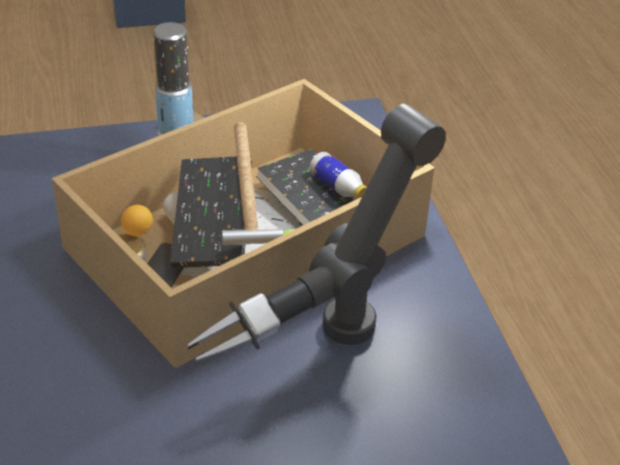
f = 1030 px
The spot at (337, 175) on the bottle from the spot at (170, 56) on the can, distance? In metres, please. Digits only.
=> 0.4
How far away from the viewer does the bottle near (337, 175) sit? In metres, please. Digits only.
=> 2
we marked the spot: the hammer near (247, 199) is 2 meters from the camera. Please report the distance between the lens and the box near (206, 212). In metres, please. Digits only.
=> 2
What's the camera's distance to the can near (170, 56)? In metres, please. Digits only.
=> 2.1
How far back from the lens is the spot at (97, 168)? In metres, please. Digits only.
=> 2
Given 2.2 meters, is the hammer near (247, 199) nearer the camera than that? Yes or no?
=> yes
